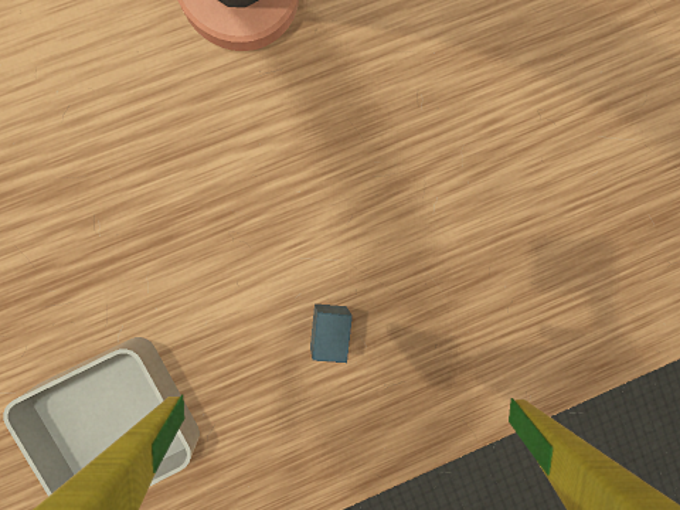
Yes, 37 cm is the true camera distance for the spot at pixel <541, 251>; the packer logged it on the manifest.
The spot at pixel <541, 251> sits 37 cm from the camera.
